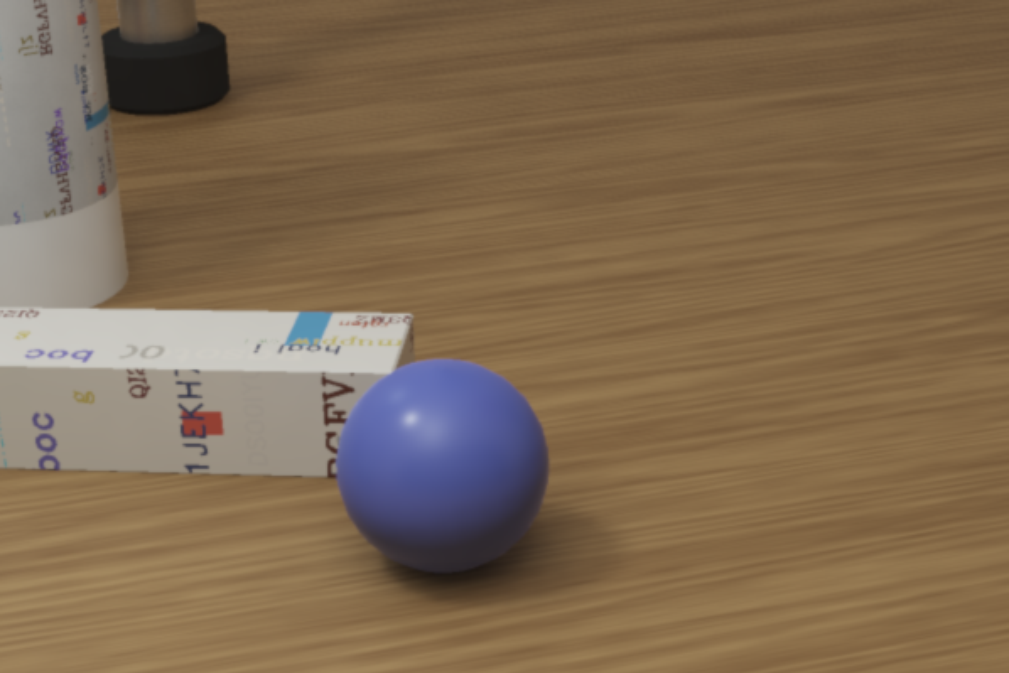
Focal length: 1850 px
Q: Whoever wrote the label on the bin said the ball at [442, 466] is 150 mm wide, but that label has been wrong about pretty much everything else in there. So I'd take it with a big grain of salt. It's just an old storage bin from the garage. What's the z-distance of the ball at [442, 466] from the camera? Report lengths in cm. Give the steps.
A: True span: about 5.9 cm
Edges: (336, 466), (547, 466)
Apparent span = 547 - 336 = 211 px
Distance = focal length * true span / apparent span = 1850 * 5.9 / 211 = 51.7 cm
